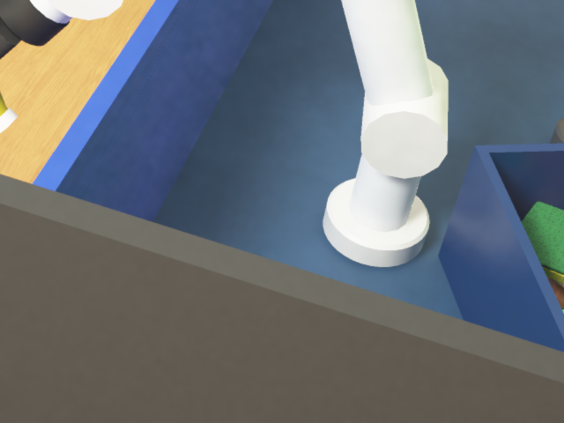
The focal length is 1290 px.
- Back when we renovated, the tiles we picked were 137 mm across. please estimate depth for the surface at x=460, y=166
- around 1613 mm
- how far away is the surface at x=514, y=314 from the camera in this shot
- around 1294 mm
